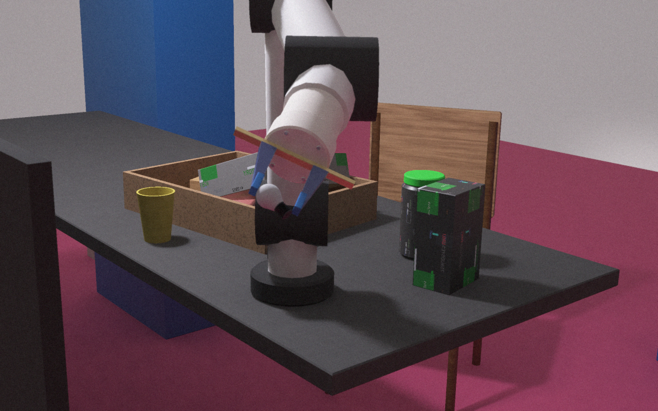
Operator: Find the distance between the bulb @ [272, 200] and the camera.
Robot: 746 millimeters.
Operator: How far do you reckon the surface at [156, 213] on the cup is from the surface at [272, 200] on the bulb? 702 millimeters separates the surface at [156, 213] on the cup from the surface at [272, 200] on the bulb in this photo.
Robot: 702 millimeters.
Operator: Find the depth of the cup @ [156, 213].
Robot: 1404 millimeters.
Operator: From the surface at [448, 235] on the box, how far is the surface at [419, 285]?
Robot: 101 millimeters.
